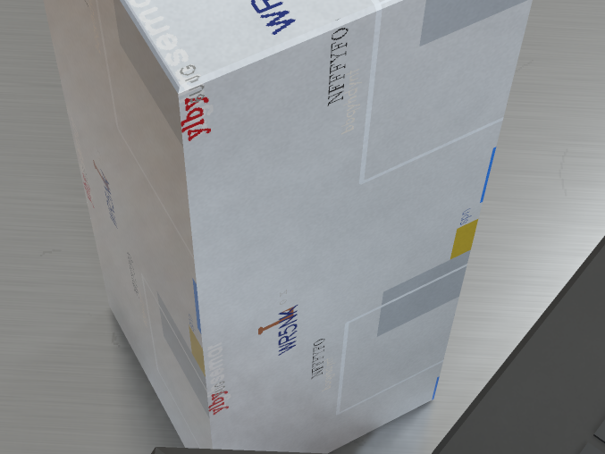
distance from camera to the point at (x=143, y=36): 21 centimeters.
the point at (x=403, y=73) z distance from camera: 24 centimeters.
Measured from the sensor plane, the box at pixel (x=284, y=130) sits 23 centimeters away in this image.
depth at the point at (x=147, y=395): 38 centimeters.
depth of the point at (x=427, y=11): 22 centimeters.
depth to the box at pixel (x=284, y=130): 23 centimeters.
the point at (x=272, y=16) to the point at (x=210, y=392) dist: 11 centimeters.
